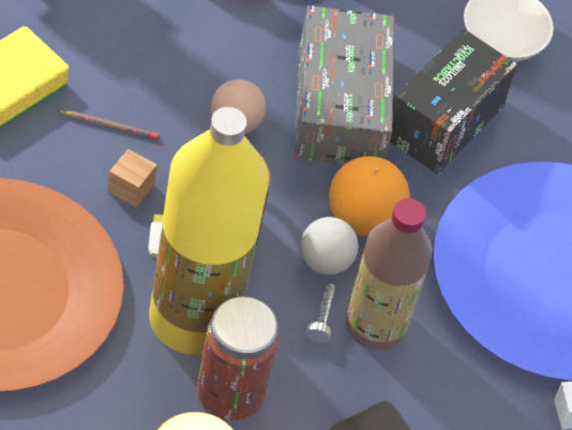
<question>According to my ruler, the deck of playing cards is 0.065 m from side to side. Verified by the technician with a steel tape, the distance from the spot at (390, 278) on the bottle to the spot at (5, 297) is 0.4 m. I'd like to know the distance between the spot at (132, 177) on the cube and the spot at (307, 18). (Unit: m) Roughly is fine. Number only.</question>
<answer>0.3</answer>
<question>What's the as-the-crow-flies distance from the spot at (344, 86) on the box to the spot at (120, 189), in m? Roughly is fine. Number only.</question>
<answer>0.3</answer>
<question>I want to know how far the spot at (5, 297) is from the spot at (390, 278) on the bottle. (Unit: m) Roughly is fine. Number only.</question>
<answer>0.4</answer>
